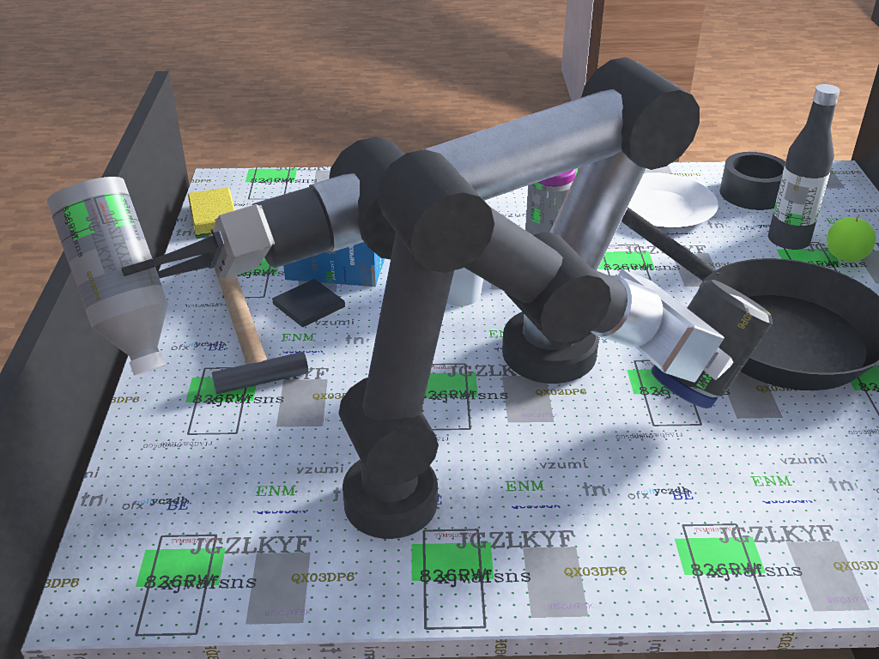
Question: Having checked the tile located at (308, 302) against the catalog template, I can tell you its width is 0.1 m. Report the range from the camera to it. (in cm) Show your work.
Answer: Physical size ≈ 10.0 cm (as stated)
Edge pixels: (285, 313), (332, 291)
Apparent size = √((332 − 285)² + (313 − 291)²) = 52 px
Focal length ≈ 970 px
Depth = focal length × physical size ÷ apparent size = 970 × 10.0 ÷ 52 = 186.5 cm
